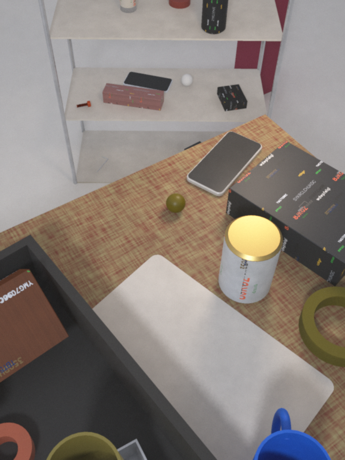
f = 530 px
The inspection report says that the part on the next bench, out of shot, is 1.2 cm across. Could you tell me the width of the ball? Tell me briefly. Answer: About 2.9 cm across.
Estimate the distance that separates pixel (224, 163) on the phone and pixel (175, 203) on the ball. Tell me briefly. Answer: Close to 13.6 cm.
